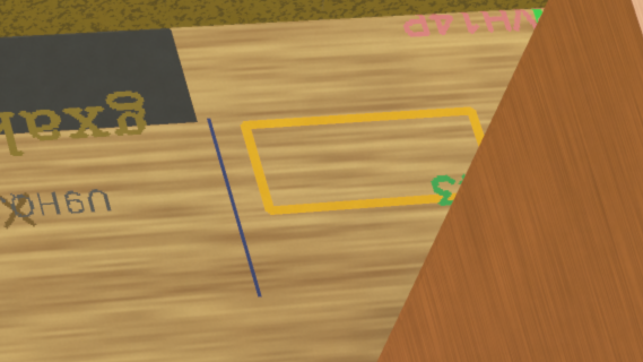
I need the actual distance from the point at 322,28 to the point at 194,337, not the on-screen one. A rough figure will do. 12 cm
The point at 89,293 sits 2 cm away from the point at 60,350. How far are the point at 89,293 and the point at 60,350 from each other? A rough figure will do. 2 cm
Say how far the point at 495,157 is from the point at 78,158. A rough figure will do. 26 cm
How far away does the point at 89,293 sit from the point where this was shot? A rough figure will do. 104 cm
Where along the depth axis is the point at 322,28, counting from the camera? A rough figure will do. 111 cm
